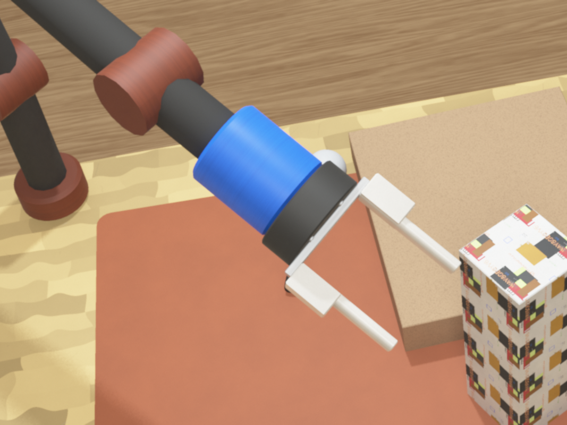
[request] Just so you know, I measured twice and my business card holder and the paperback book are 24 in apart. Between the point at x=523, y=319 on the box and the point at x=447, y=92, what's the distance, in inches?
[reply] 52 in
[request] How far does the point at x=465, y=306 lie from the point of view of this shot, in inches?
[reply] 40.5 in
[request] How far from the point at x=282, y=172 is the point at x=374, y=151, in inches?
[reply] 15.4 in
